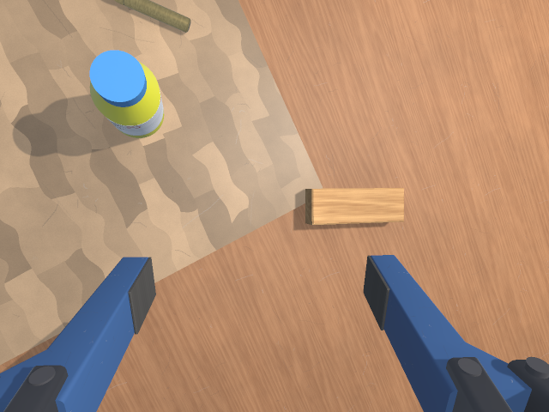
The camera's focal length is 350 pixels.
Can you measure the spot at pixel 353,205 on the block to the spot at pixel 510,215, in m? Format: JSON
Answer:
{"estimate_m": 0.217}
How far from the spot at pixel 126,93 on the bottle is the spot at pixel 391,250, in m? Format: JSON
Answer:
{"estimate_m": 0.293}
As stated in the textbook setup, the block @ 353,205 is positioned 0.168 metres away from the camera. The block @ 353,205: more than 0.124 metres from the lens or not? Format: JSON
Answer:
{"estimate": true}
